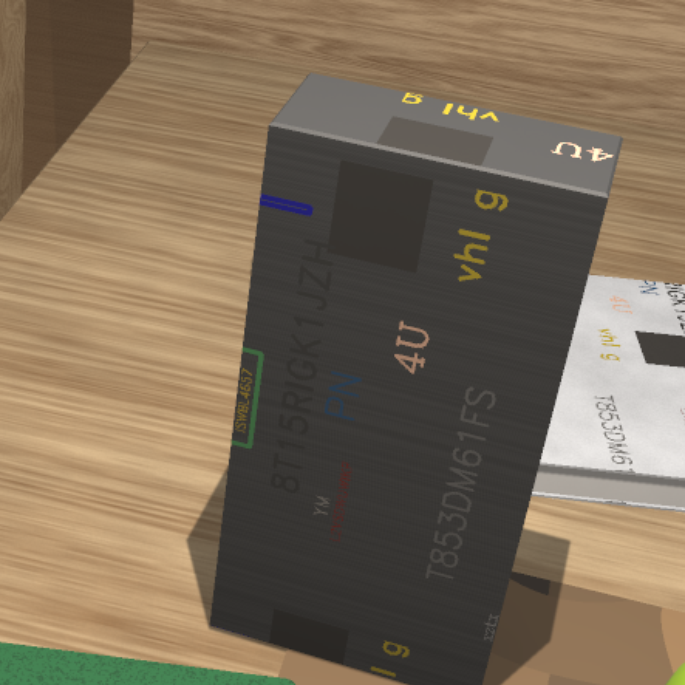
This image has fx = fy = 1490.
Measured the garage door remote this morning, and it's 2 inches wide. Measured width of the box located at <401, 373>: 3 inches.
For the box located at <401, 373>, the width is 3 inches.
